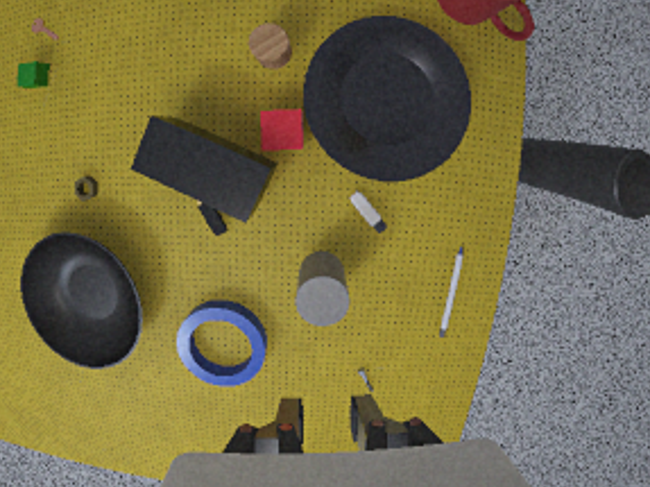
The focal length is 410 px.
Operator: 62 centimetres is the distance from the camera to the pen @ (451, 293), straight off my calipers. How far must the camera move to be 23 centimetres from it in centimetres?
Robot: 39 centimetres.
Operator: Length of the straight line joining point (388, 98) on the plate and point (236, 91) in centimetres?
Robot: 21.4 centimetres.
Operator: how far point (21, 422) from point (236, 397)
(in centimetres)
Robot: 57.5 centimetres.
